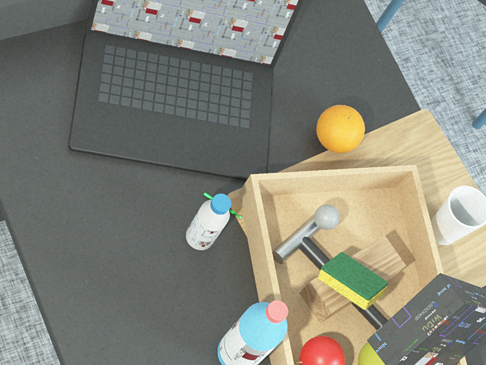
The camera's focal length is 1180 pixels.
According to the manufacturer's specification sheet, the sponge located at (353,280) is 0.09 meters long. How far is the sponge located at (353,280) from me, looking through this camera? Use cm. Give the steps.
Real span = 9.0 cm (given)
Opposite edges: (327, 263), (379, 298)
Span in the image = sqrt((379 - 327)**2 + (298 - 263)**2) = 63 px
Distance = focal length * real span / span in the image = 1180 * 9.0 / 63 = 168.6 cm
